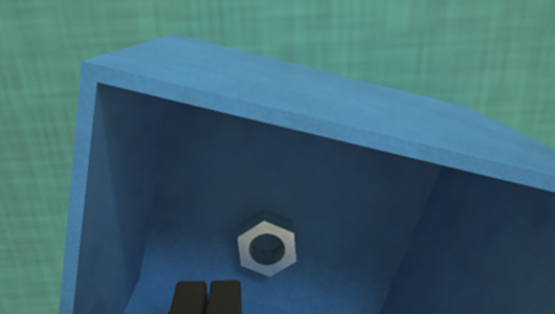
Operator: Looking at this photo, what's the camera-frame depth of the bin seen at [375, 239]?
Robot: roughly 16 cm
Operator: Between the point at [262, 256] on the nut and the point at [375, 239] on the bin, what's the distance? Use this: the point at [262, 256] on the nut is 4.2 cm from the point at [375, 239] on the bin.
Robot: 4.2 cm
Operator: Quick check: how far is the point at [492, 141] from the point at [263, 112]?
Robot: roughly 5.3 cm
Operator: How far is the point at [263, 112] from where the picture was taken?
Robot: roughly 7.2 cm
